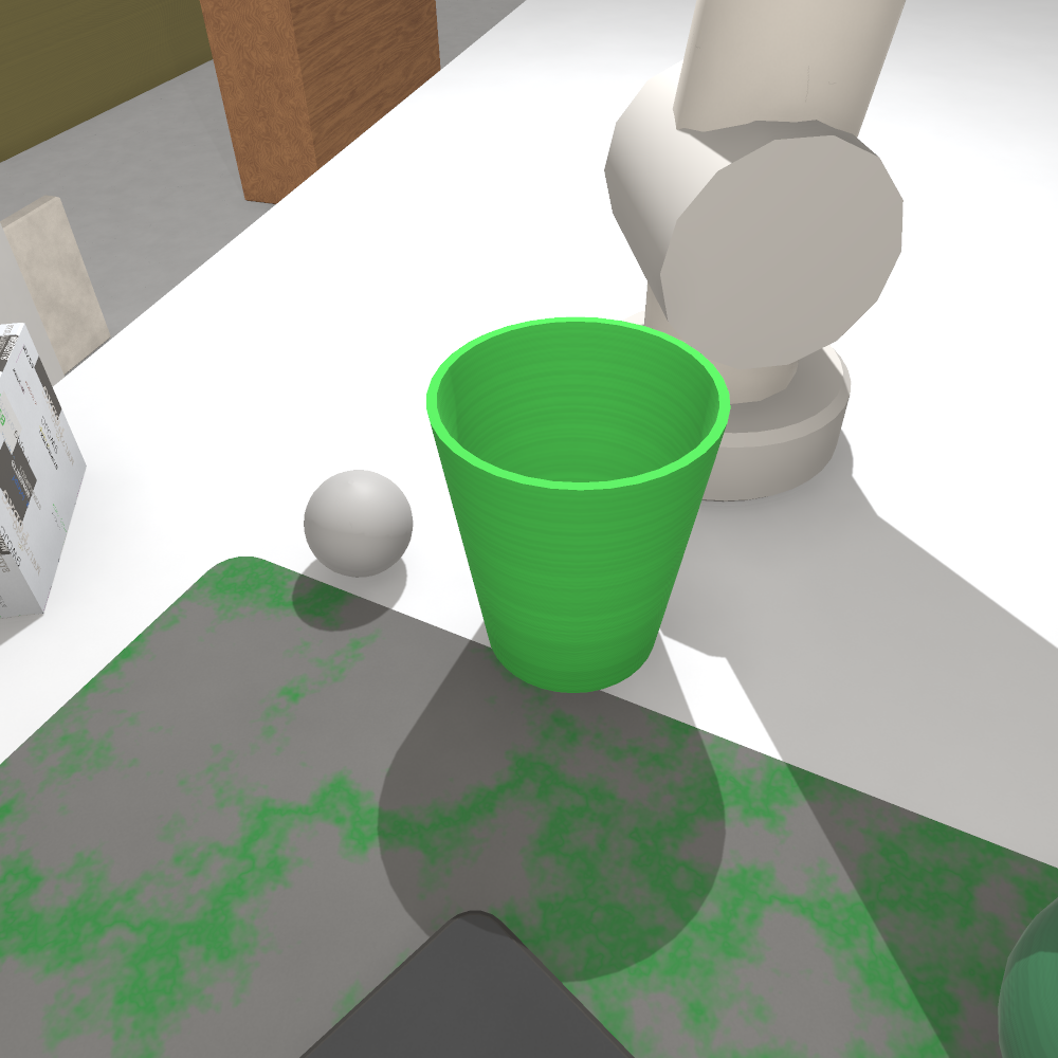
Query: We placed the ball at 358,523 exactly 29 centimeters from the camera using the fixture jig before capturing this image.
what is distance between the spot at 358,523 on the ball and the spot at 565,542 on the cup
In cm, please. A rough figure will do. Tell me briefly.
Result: Straight line: 9 centimeters.
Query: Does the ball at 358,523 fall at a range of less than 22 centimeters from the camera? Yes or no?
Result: No.
